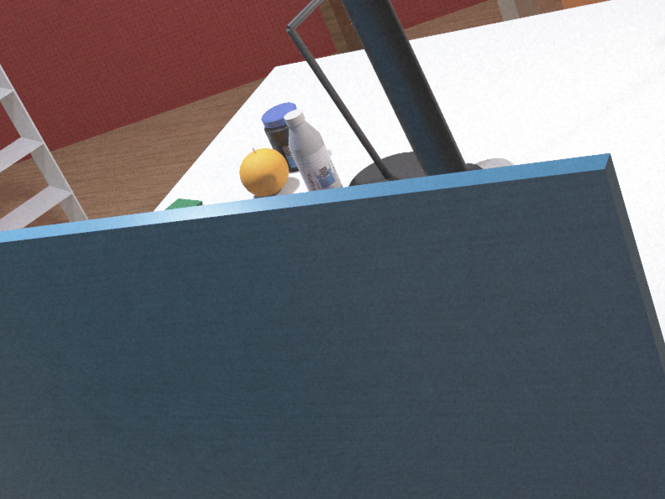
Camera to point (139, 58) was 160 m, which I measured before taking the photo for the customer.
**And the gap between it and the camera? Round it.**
I think there's been a mix-up: it looks like 4.82 m, not 160 m.

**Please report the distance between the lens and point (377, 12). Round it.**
Around 1.16 m.

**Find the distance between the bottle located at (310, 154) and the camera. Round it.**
That's 1.72 m.

